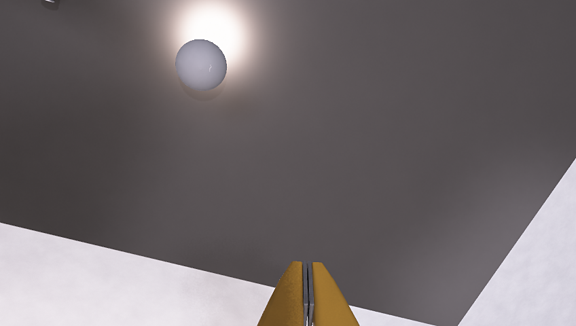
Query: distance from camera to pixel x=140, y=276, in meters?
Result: approx. 0.757 m
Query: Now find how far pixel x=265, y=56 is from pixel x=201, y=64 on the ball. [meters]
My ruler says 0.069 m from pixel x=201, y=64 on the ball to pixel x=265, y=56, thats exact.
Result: 0.069 m
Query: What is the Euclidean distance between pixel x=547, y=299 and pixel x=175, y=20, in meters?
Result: approx. 2.226 m
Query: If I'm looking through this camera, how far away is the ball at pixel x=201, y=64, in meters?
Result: approx. 0.268 m
